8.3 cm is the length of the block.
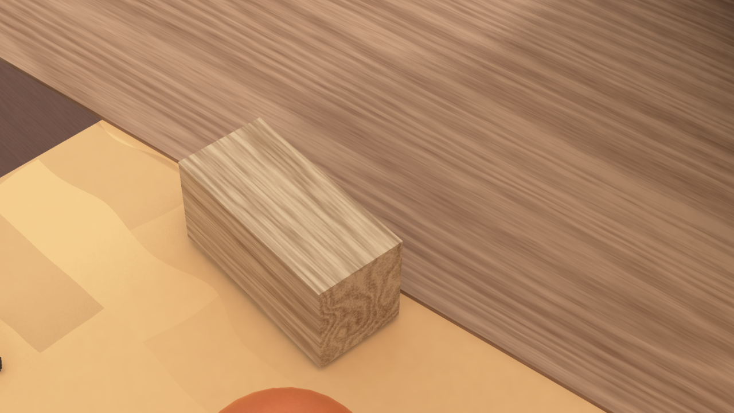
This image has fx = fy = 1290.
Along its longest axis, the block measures 8.3 cm.
